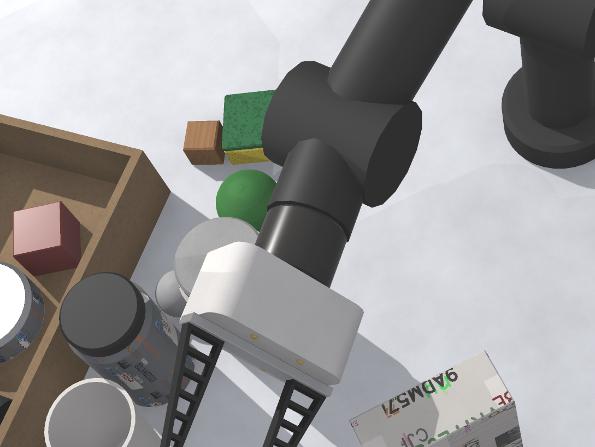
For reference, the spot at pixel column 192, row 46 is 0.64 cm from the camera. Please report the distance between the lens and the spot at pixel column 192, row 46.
It looks closer to 110.3 cm, so I'd double-check that 0.64 cm.

